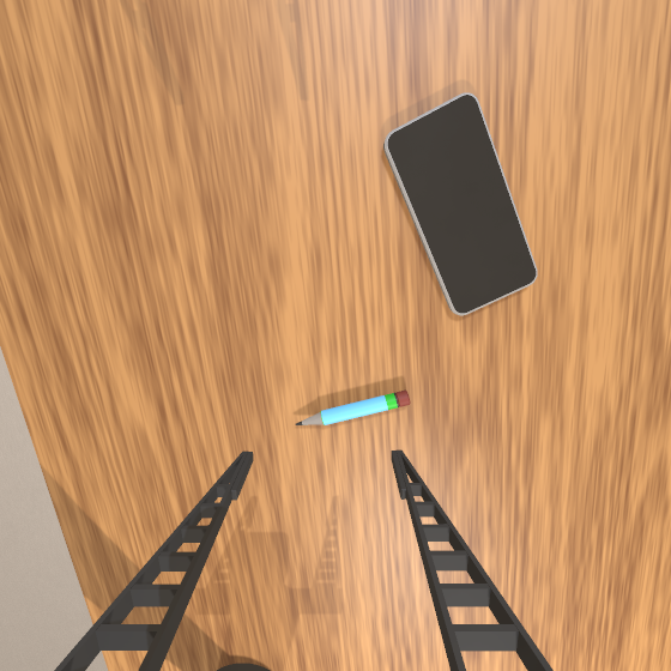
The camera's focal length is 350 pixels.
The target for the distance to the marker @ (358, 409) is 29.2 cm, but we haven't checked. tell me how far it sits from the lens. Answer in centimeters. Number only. 28.8
